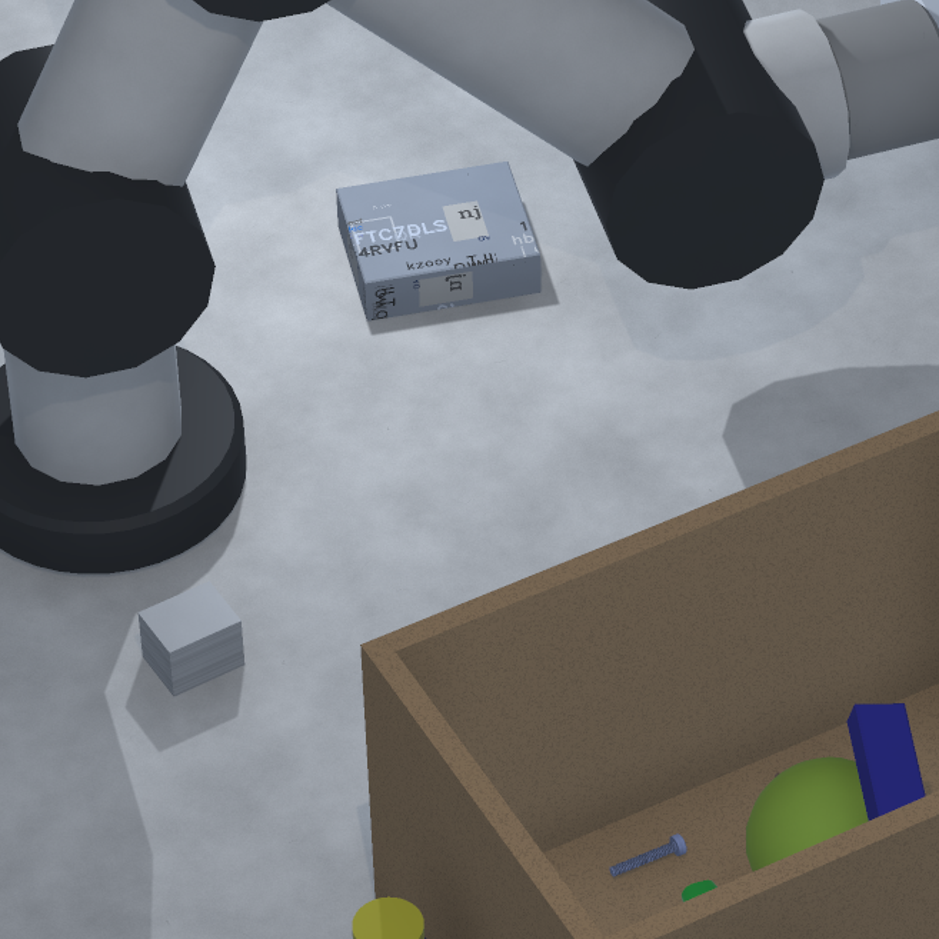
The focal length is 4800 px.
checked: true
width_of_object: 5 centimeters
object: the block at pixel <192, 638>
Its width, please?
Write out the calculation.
True span ≈ 5.0 cm (from the question)
There's nothing to calculate: the width is 5.0 cm.
